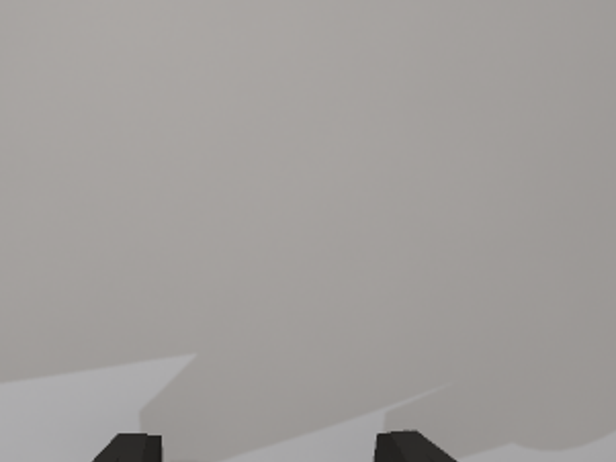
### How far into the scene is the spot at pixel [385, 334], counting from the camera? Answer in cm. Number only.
10.1

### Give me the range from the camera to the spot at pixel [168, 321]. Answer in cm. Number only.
9.5

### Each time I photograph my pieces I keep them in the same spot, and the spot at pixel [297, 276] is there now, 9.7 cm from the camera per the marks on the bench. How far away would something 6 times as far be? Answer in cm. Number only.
58.2

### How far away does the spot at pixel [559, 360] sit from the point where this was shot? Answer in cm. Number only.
10.7

